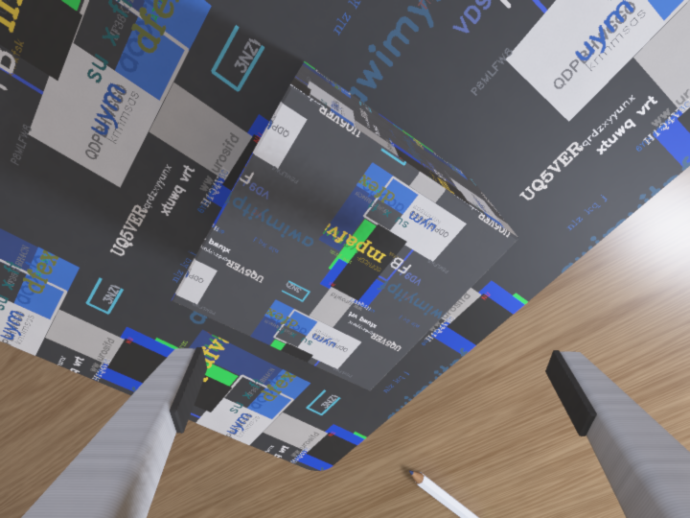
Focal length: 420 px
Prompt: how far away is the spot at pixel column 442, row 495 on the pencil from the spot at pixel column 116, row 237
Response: approx. 29.9 cm

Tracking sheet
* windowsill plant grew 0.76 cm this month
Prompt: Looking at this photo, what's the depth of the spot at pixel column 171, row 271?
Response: approx. 22.7 cm

